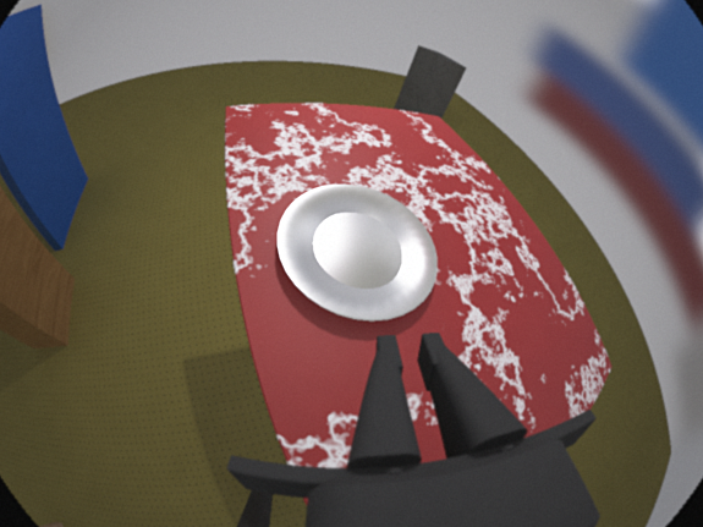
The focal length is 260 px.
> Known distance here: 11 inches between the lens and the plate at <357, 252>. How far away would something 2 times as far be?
22 inches.
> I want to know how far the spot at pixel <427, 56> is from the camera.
Around 59 inches.
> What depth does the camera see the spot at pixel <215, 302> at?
Around 36.8 inches.
